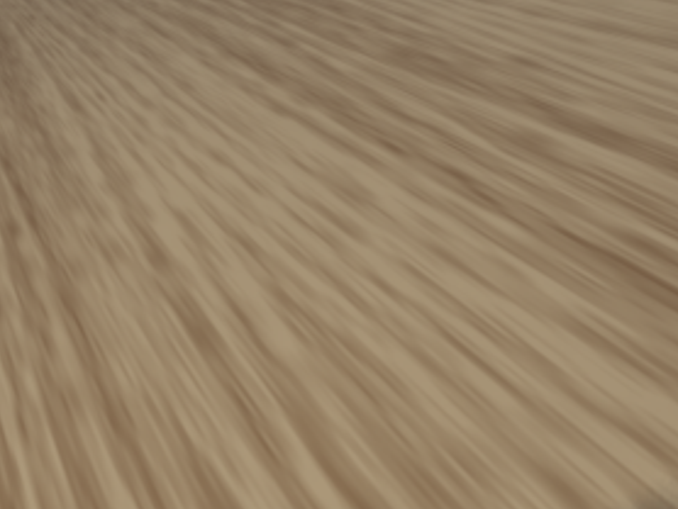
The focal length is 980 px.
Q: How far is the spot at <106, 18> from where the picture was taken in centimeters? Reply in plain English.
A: Seen from the camera, the spot at <106, 18> lies at a depth of 55.4 cm.
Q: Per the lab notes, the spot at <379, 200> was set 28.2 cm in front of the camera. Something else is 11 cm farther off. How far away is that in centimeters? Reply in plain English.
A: That comes to 39.2 cm.
